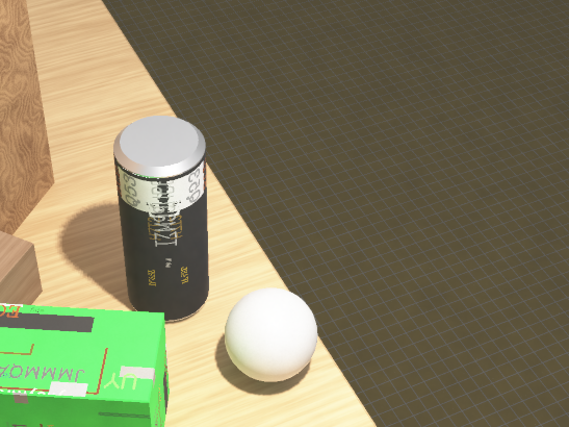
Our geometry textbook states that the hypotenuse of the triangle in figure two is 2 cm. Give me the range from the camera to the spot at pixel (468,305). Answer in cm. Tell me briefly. Depth: 193.5 cm.
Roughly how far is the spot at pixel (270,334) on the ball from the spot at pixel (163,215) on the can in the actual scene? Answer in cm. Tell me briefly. Straight line: 9.3 cm.
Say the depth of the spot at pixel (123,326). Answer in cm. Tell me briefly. Somewhere near 60.5 cm.
